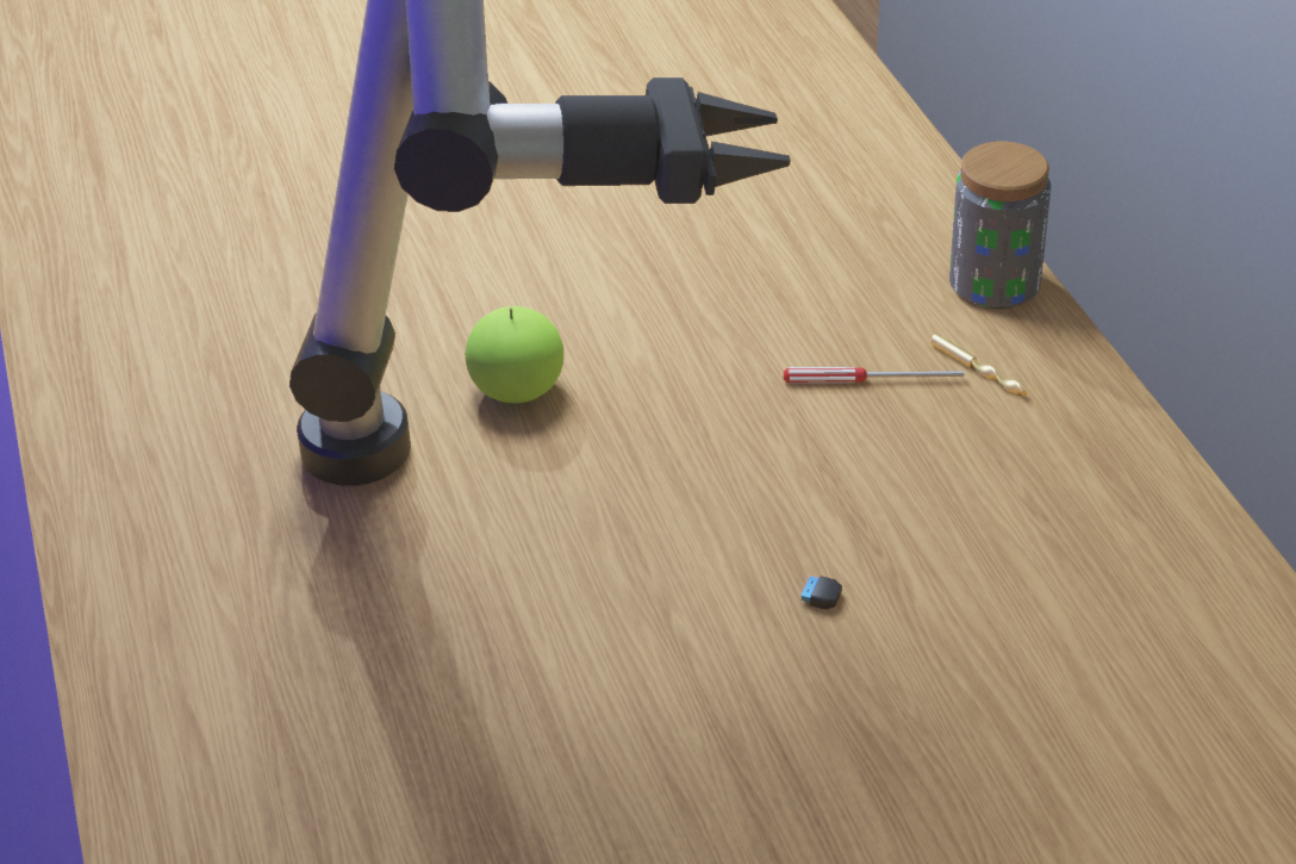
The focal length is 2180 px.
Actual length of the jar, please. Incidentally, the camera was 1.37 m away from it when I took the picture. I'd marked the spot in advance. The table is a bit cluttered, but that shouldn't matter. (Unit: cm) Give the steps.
Distance = 137.0 cm (your figure)
Opposite edges: (991, 308), (1007, 142)
Size in the image = √((1007 − 991)² + (308 − 142)²) = 167 px
Real size = distance × size in the image ÷ focal length = 137.0 × 167 ÷ 2180 = 10.5 cm
